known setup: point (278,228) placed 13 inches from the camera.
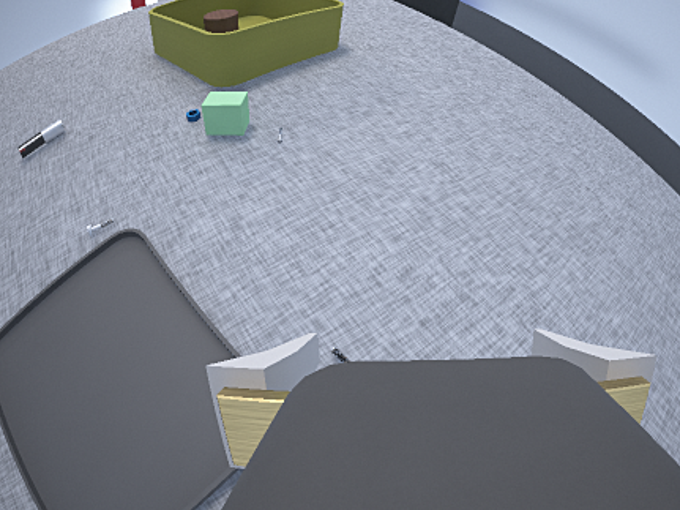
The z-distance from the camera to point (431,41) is 26 inches.
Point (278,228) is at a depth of 13 inches.
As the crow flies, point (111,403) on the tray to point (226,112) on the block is 12 inches.
